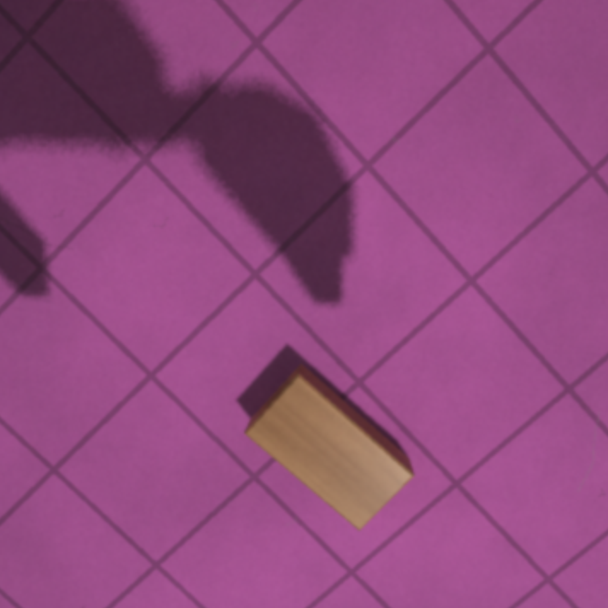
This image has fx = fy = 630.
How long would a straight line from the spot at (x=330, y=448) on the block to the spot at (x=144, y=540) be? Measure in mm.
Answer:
approximately 86 mm
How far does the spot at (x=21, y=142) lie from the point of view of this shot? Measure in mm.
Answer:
approximately 222 mm
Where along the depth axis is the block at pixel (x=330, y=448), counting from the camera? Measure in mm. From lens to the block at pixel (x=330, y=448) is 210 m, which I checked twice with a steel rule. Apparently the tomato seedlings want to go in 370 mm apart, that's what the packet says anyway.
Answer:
It looks closer to 212 mm, so I'd double-check that 210 m.
